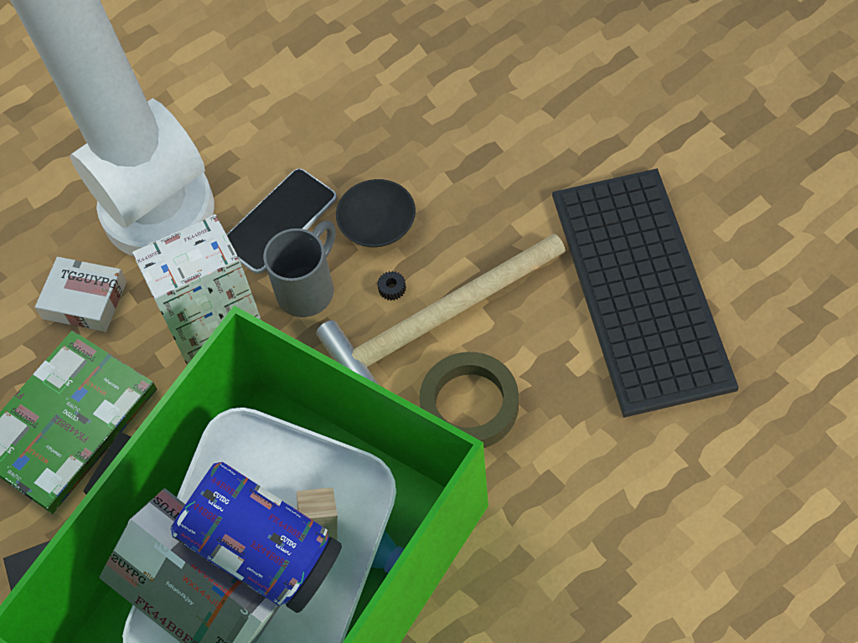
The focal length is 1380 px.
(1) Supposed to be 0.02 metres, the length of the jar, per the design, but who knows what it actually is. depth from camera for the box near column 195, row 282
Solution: The distance between the lens and the box near column 195, row 282 is 1.45 metres.
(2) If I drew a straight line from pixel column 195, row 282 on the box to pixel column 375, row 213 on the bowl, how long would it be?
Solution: From pixel column 195, row 282 on the box to pixel column 375, row 213 on the bowl it is 0.29 metres.
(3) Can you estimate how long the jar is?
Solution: The overall length of the jar works out to 0.14 metres.
